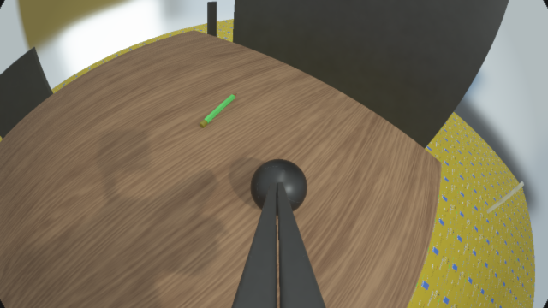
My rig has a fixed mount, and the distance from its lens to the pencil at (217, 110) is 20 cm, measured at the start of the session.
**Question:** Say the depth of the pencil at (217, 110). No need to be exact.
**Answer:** 20 cm

